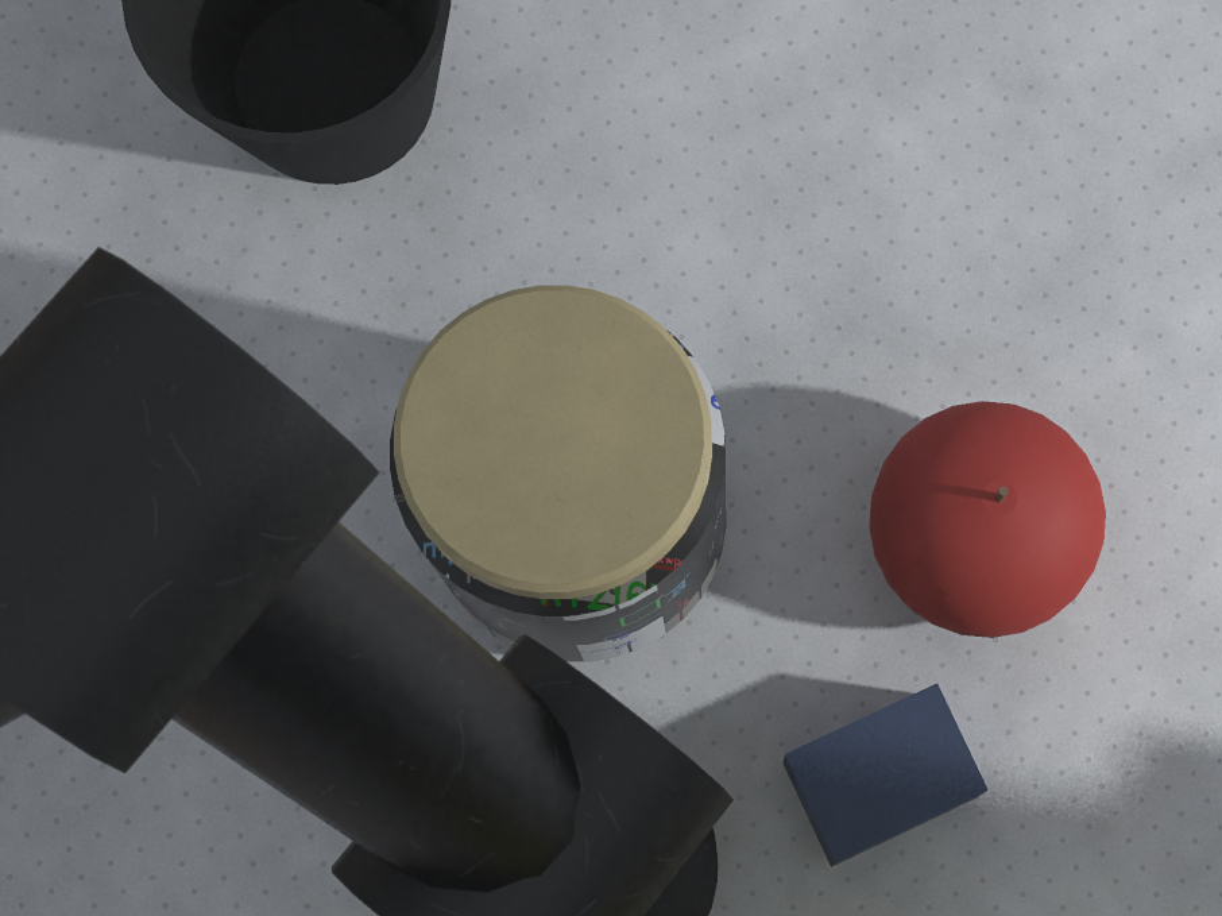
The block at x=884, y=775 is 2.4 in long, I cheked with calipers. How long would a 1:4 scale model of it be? 0.6 in
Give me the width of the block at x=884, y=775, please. 1.7 in
